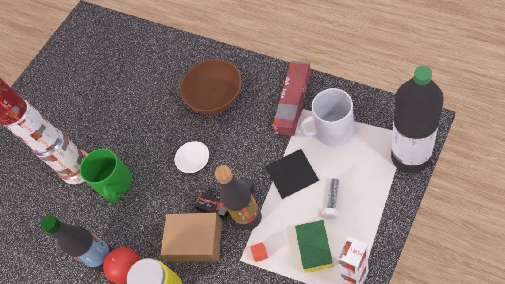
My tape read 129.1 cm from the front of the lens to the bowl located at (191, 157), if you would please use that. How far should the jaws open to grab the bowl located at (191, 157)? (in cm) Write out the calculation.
Distance from the camera = 129.1 cm (given)
Opposite edges: (179, 169), (204, 144)
Apparent span = √((204 − 179)² + (169 − 144)²) = 35 px
Focal length ≈ 520 px
Real span = distance from the camera × apparent span ÷ focal length = 129.1 × 35 ÷ 520 = 8.7 cm
